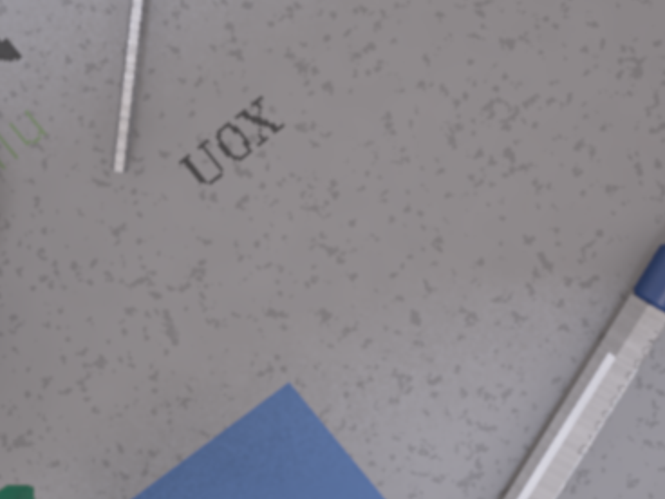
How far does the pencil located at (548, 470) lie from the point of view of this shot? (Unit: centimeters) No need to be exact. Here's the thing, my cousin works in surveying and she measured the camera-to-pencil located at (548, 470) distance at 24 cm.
That's 24 cm.
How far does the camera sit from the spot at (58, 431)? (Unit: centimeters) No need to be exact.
25 cm from the camera.
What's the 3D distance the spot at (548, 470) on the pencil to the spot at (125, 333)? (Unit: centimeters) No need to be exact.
I get 11 cm.
